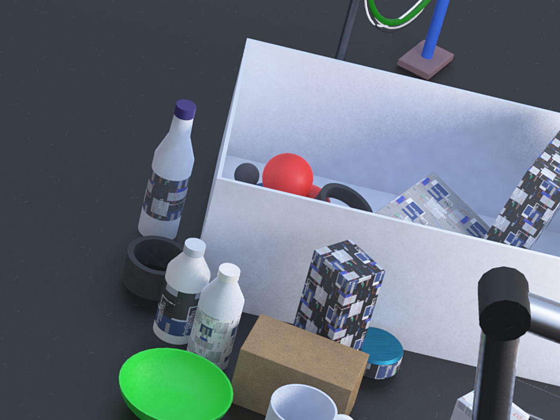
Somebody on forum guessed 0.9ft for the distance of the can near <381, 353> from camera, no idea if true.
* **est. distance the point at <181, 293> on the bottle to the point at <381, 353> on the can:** 1ft
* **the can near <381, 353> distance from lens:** 10.8ft
